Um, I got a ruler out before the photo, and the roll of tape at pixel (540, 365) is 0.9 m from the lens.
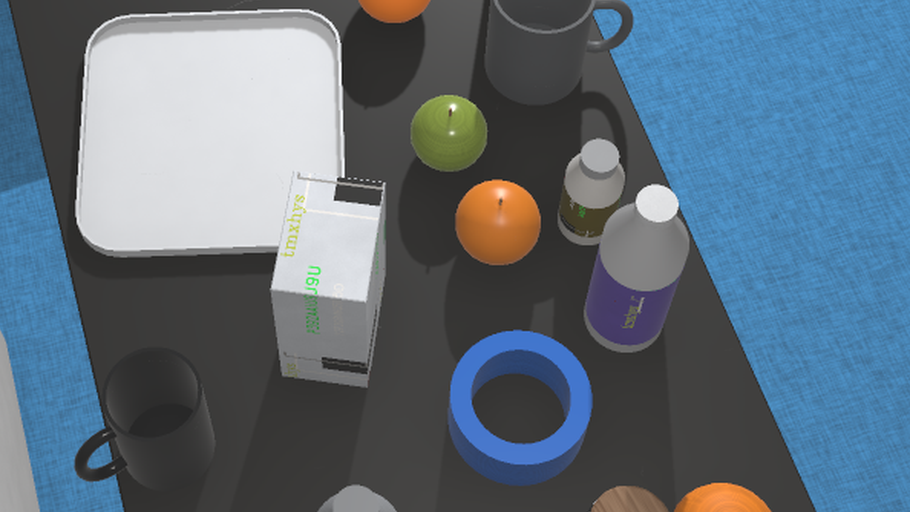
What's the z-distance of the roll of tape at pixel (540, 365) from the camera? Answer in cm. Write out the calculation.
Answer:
Distance = 90.0 cm (given)
So the depth is 90.0 cm.
